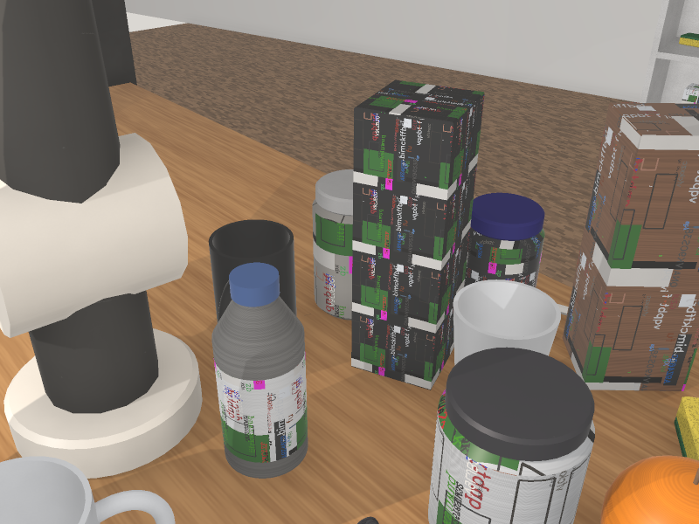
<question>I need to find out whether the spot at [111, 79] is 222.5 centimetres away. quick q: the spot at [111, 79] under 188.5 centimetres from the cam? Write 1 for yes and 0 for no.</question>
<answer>1</answer>
